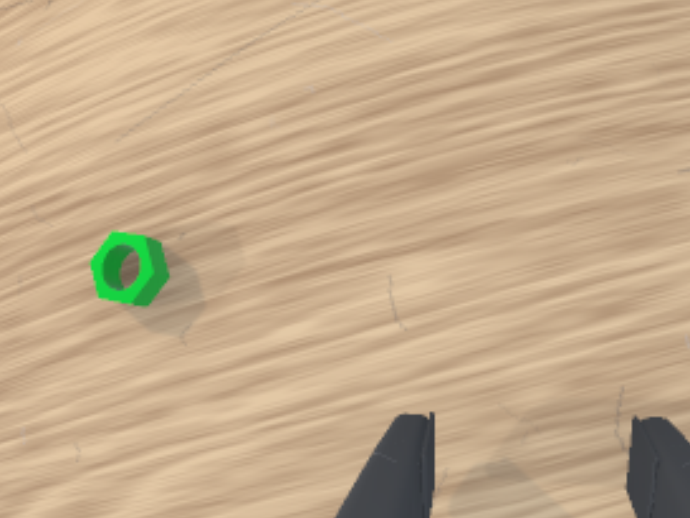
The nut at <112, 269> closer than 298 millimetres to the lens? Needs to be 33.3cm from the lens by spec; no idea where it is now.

Yes

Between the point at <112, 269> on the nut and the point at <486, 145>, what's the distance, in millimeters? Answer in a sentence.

The distance is about 93 millimetres.

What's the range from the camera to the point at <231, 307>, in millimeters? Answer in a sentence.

It's roughly 168 millimetres from the lens.

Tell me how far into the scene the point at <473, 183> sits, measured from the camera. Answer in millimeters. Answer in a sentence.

I'd estimate 159 millimetres.

